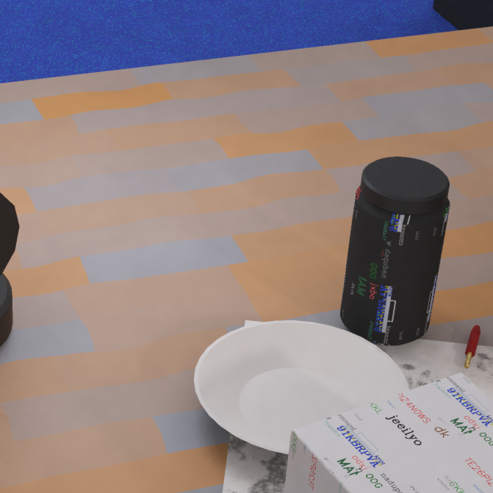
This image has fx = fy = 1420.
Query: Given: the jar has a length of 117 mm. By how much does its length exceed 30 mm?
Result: 87 mm
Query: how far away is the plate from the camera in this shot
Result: 851 mm
